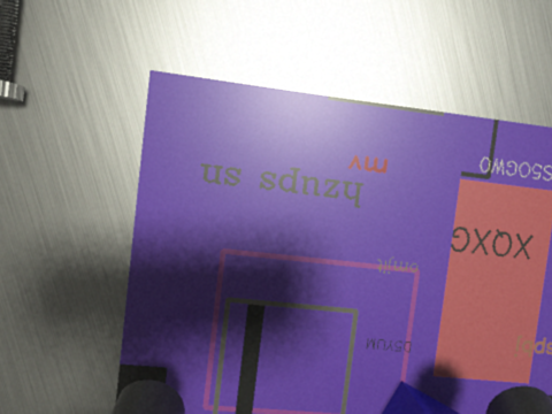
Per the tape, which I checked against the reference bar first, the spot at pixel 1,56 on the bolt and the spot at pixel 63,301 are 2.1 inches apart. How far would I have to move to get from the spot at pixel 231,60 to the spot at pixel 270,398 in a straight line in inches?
2.9 inches
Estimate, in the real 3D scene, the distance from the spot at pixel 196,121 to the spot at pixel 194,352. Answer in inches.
1.8 inches
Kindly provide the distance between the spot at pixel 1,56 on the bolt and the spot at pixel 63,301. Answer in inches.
2.1 inches
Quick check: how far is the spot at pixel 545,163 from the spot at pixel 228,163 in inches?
2.6 inches
